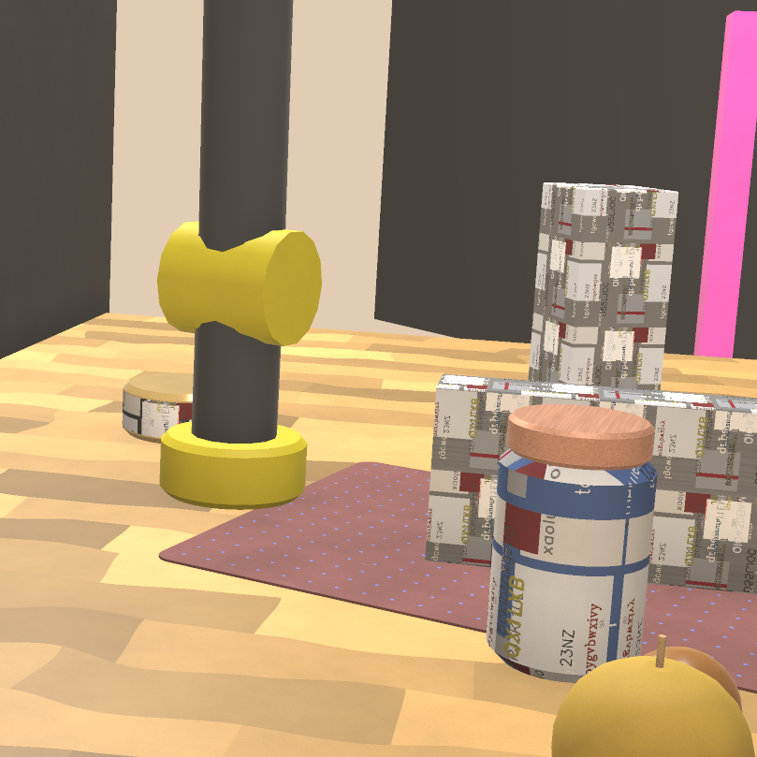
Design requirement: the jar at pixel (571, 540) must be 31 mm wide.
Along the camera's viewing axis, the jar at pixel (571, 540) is 561 mm out.
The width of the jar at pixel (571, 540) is 62 mm.
